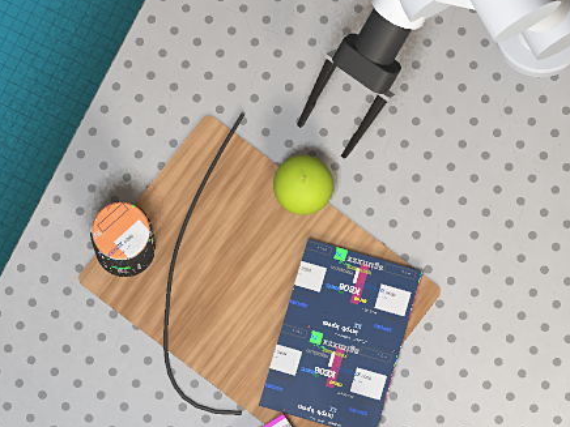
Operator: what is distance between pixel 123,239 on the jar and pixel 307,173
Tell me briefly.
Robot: Close to 0.27 metres.
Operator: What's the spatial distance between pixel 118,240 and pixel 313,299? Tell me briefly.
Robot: roughly 0.29 metres
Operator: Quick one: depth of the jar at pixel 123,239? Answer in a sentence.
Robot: The depth is 4.66 metres.
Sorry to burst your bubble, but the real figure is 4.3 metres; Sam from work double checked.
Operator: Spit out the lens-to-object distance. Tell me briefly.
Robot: 4.3 metres.
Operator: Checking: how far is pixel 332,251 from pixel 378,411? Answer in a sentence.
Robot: It comes to 0.21 metres.
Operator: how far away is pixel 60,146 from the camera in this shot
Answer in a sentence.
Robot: The camera is 5.3 metres from pixel 60,146.
